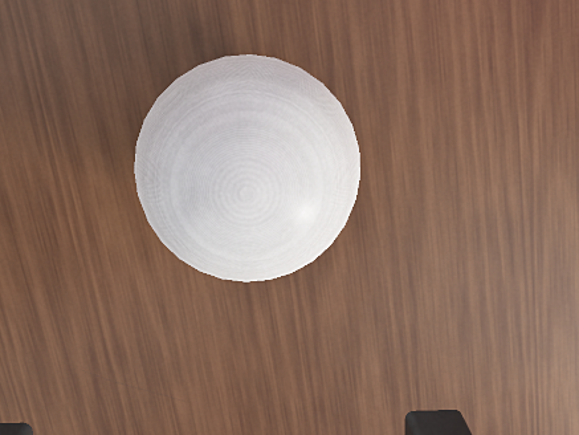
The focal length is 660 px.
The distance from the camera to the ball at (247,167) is 140mm.
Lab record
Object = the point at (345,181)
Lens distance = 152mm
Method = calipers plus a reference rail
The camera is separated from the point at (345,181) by 152mm.
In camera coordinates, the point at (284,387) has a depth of 215mm.
